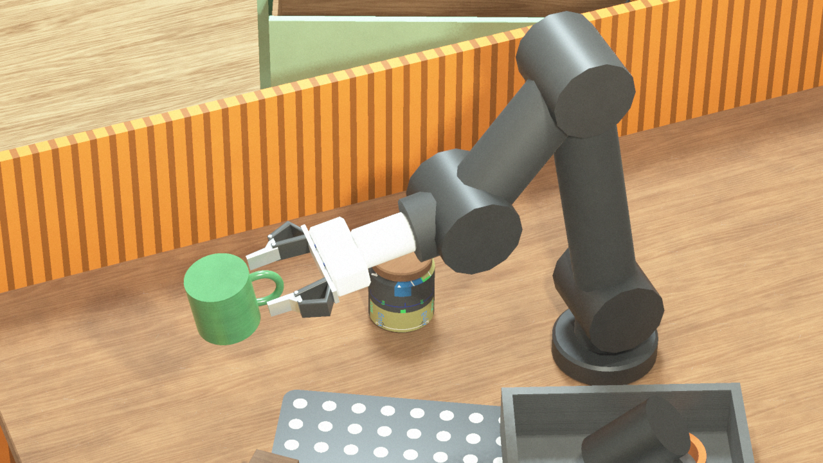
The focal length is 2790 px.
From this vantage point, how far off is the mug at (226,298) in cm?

Approximately 328 centimetres.

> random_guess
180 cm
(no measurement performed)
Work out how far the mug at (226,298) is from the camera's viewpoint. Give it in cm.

About 328 centimetres.

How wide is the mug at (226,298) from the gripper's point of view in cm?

11 centimetres

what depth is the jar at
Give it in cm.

About 363 centimetres from the camera.

